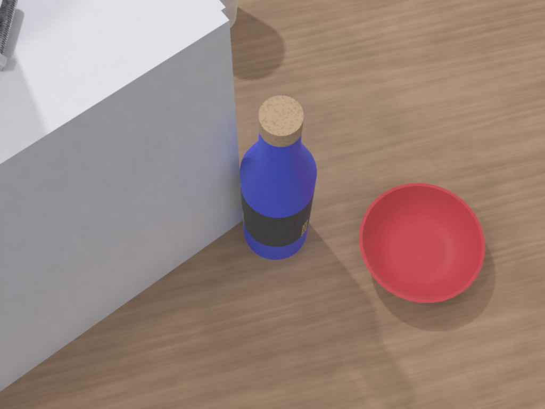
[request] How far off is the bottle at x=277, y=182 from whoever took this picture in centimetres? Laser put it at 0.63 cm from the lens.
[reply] 0.63 cm can't be right. It looks like about 55.5 cm.
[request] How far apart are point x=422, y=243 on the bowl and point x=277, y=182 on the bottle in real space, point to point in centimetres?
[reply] Roughly 21.2 cm.
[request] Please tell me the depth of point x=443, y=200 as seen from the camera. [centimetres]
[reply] Somewhere near 70.4 cm.
